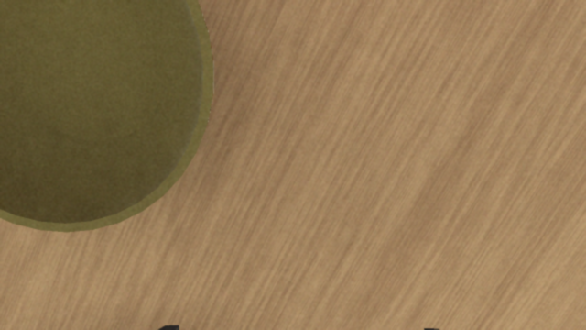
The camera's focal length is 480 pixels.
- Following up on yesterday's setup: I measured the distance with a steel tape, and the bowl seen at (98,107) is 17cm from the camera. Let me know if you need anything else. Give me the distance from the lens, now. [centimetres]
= 17
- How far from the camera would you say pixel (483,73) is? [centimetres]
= 16
